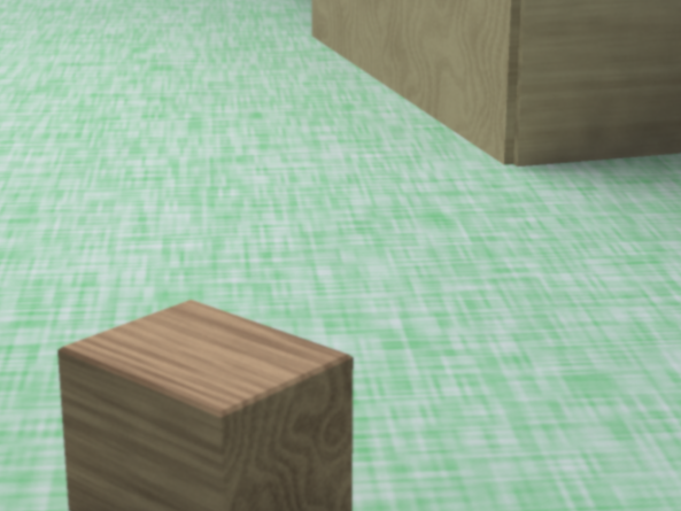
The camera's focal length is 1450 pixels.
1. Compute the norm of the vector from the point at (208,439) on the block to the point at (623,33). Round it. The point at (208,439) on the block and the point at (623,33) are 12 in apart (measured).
12 in
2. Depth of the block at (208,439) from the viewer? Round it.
about 10 in
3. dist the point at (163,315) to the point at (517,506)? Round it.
about 3 in
